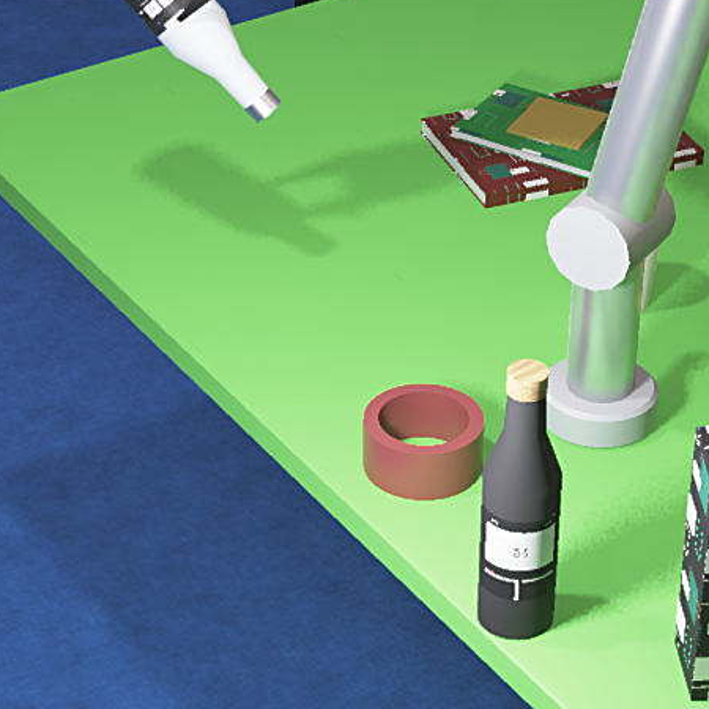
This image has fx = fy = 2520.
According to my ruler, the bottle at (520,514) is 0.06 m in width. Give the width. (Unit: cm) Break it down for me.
Actual size ≈ 6.0 cm (as stated)
No estimate is needed, so the answer is 6.0 cm.
